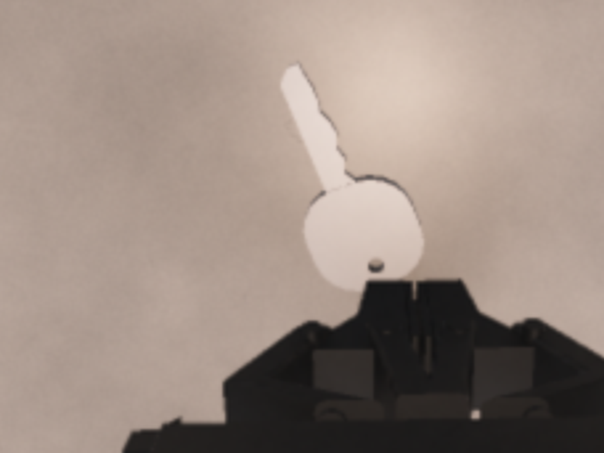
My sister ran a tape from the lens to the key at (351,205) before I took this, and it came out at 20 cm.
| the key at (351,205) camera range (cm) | 20 |
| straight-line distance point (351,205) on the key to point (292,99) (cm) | 4 |
